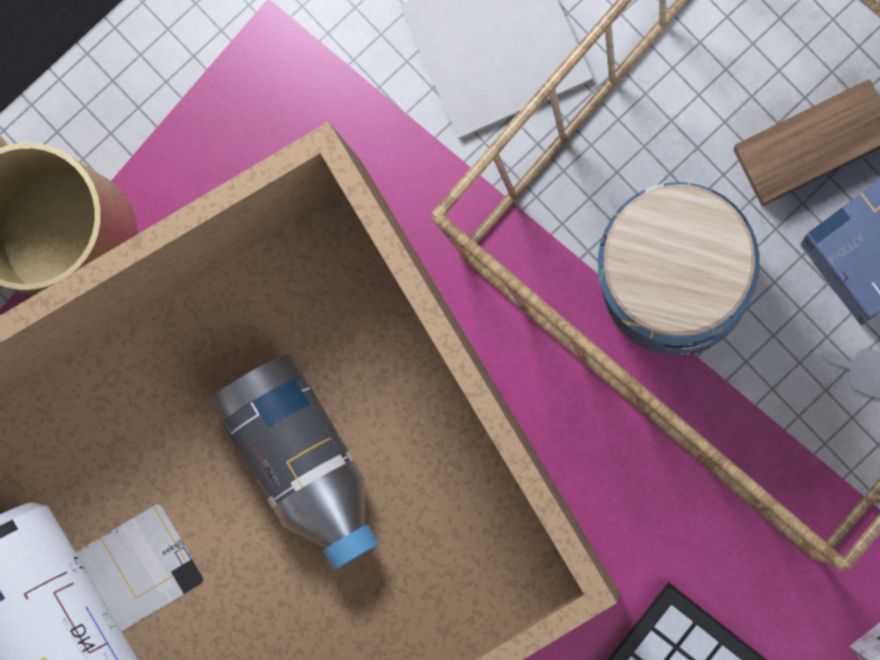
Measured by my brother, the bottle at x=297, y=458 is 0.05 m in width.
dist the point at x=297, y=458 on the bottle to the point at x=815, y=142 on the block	0.34 m
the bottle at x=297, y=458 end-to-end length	0.12 m
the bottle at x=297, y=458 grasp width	0.05 m
